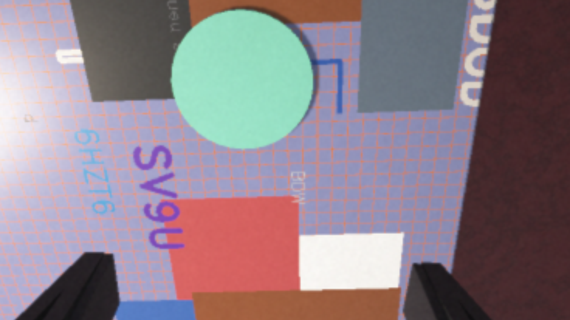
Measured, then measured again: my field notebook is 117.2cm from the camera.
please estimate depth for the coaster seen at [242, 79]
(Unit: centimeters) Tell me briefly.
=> 30.6cm or so.
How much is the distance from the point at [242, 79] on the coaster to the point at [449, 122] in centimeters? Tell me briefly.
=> 14.1cm
